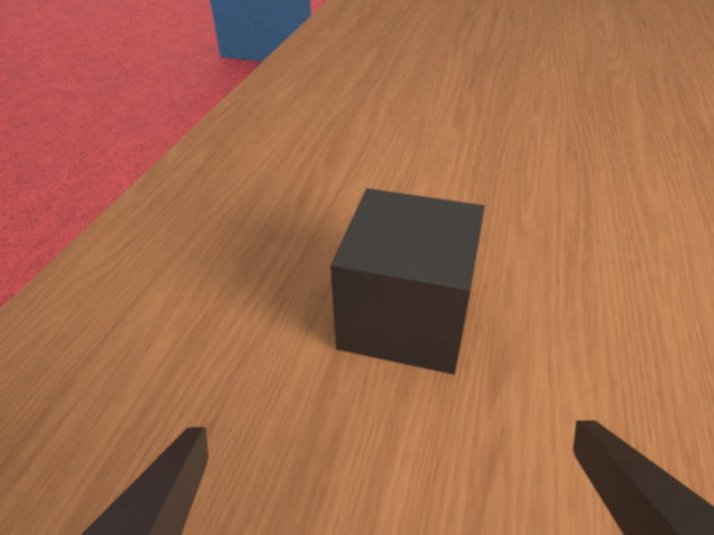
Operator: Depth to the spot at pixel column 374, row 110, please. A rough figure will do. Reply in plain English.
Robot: The scene depth at the spot at pixel column 374, row 110 is 36 cm.
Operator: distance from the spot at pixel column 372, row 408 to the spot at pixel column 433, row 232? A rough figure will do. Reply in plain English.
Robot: The direct distance between the spot at pixel column 372, row 408 and the spot at pixel column 433, row 232 works out to 7 cm.
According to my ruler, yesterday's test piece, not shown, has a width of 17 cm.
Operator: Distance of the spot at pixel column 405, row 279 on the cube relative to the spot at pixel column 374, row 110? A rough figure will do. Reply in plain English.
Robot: Taking depth into account, the spot at pixel column 405, row 279 on the cube and the spot at pixel column 374, row 110 are 21 cm apart.
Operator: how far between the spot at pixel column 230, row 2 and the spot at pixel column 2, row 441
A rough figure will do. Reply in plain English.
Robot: Straight-line distance, the spot at pixel column 230, row 2 to the spot at pixel column 2, row 441: 210 cm.
